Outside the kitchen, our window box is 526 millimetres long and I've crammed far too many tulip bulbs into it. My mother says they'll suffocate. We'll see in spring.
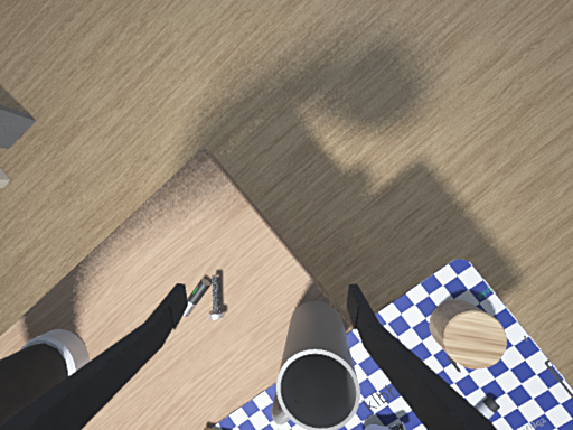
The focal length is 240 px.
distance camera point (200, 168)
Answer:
307 millimetres
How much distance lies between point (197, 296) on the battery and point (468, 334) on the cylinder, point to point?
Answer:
299 millimetres
